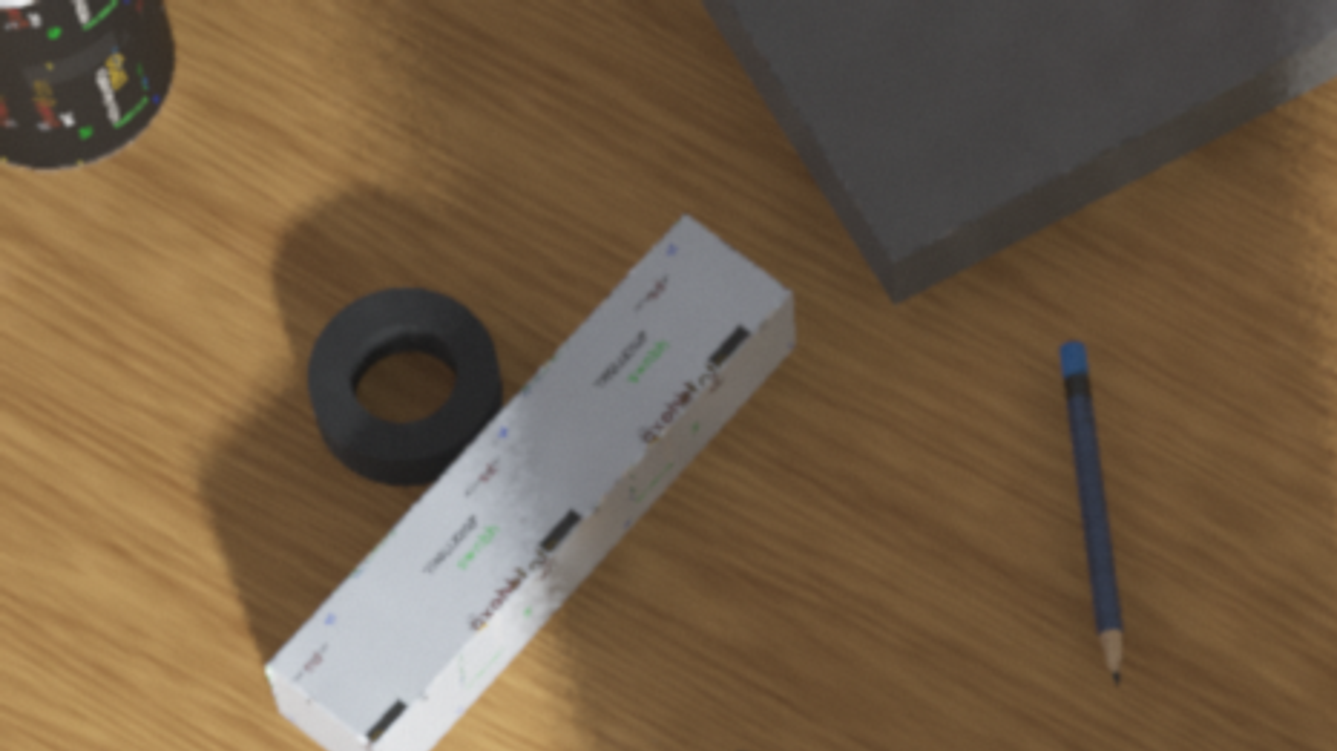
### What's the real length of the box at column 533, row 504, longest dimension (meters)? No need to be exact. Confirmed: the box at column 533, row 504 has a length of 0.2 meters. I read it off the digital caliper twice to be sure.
0.2 meters

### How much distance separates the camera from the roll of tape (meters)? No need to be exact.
1.7 meters

